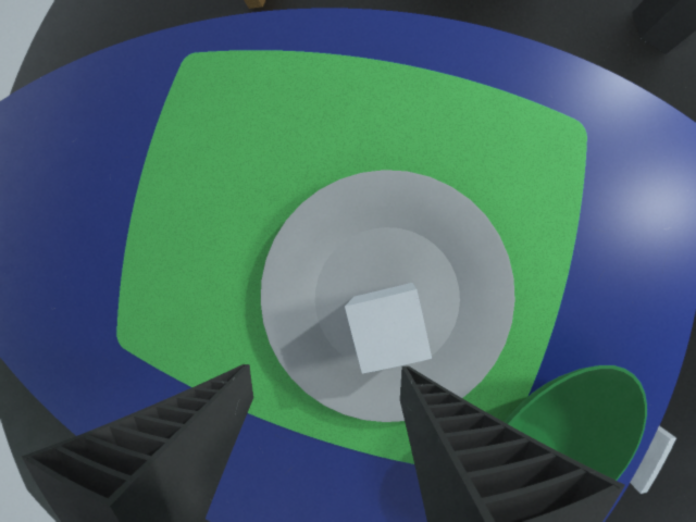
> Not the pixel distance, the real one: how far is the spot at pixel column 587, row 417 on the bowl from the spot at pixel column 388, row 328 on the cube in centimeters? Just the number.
25.2
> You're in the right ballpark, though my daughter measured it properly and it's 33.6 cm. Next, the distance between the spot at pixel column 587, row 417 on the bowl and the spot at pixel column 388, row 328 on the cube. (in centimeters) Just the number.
33.6
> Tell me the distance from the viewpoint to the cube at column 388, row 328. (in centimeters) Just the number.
28
